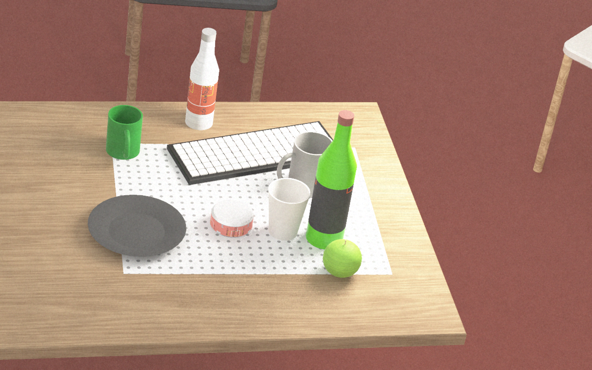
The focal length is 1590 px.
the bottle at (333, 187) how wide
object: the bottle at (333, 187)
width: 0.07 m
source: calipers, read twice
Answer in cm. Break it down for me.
Actual span = 7.0 cm, as given
Answer: 7.0 cm
